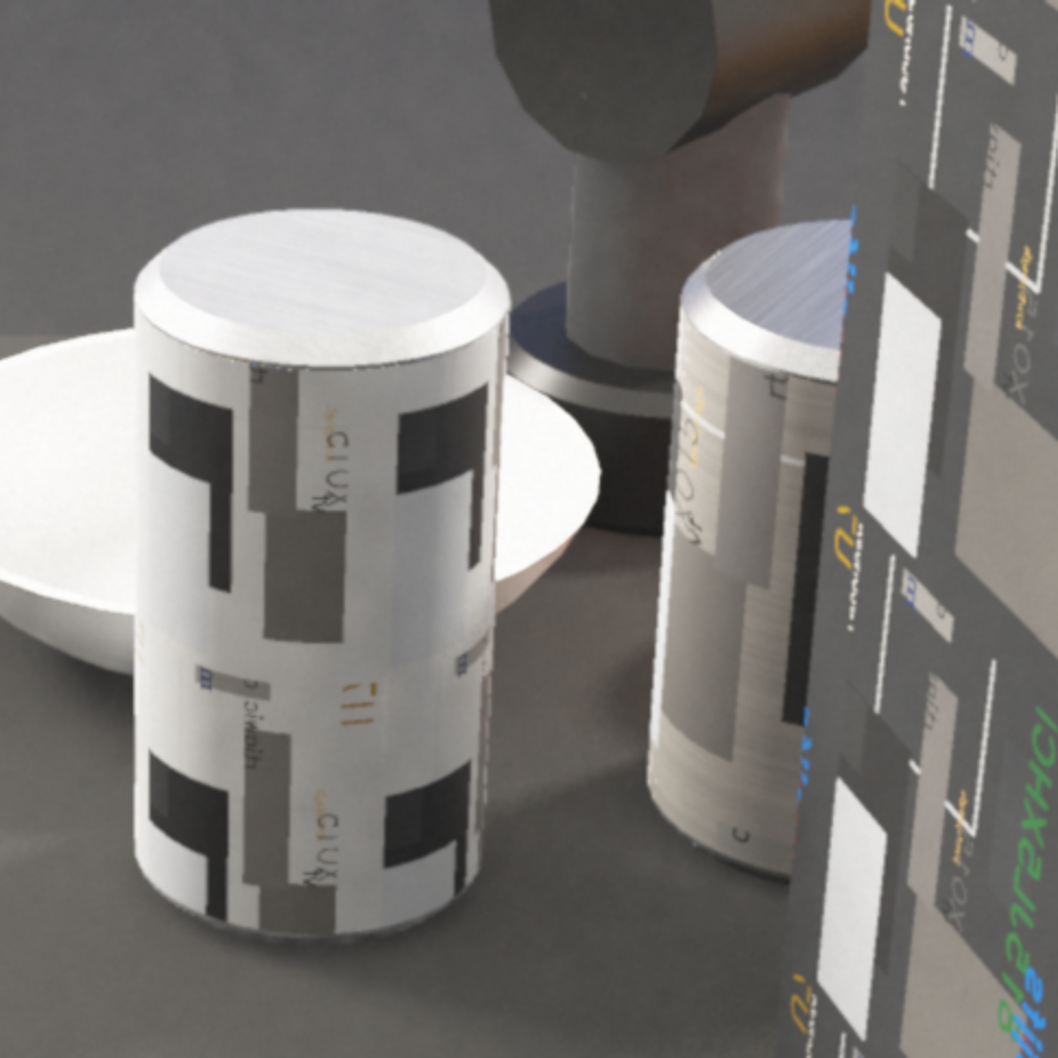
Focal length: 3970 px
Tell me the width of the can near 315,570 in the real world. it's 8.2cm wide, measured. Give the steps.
True span ~ 8.2 cm, as given
There's nothing to calculate: the width is 8.2 cm.
